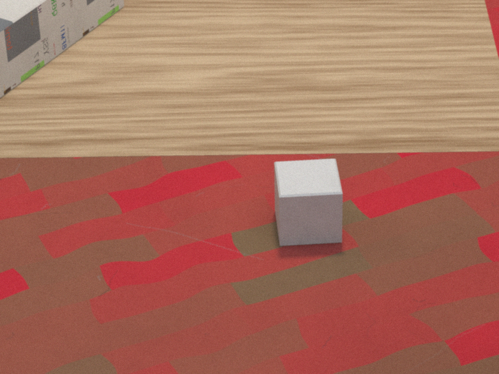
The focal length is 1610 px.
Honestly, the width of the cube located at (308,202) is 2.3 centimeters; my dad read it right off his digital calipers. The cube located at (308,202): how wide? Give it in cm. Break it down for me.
True span = 2.3 cm (as stated)
Answer: 2.3 cm
